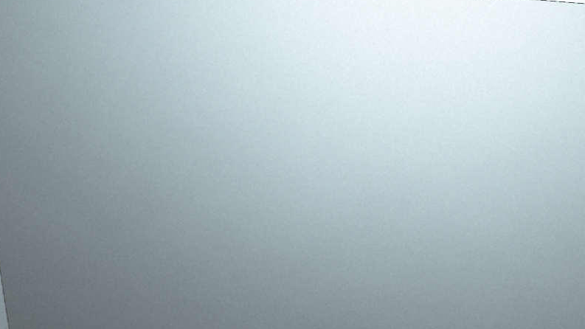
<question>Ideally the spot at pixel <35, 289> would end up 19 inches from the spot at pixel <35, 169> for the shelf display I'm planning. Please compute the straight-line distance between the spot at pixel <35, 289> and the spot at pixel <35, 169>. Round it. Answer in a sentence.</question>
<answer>It comes to 3 inches.</answer>
